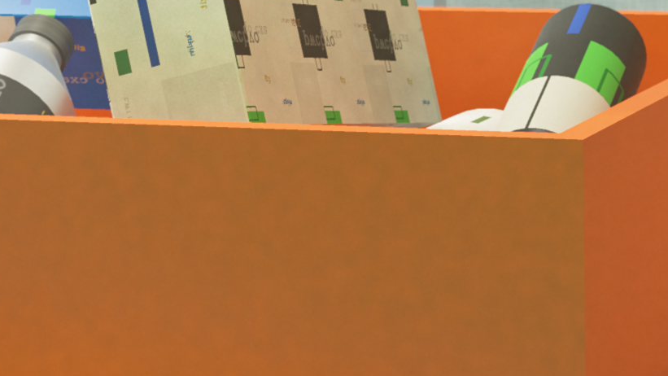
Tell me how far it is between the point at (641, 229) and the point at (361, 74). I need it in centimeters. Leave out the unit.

20.1

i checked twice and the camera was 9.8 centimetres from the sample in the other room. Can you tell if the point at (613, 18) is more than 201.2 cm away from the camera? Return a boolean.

False

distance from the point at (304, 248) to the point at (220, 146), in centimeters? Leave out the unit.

5

